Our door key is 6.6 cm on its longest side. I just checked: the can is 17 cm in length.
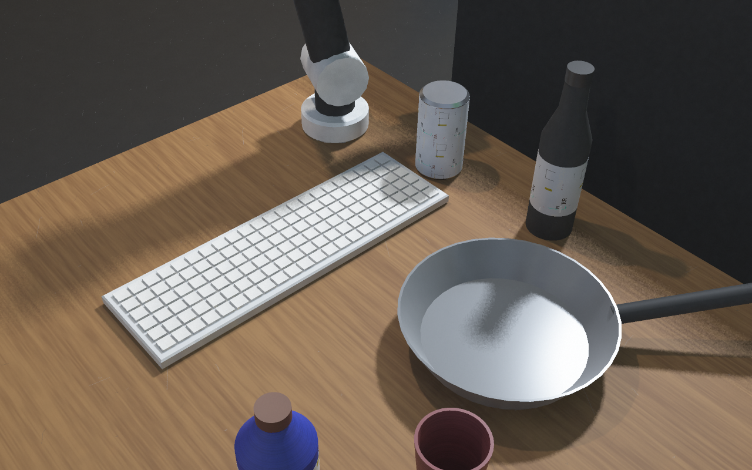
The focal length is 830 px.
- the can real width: 8 cm
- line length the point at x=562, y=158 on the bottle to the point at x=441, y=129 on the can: 23 cm
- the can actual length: 17 cm
